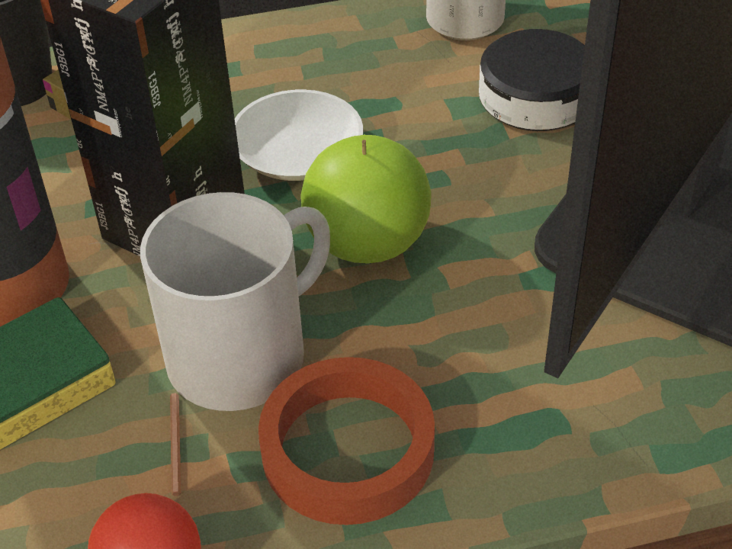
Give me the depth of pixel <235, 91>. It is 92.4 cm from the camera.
92.4 cm from the camera.

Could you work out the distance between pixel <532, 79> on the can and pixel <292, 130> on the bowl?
It comes to 17.6 cm.

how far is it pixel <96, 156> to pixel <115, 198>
Straight line: 3.3 cm.

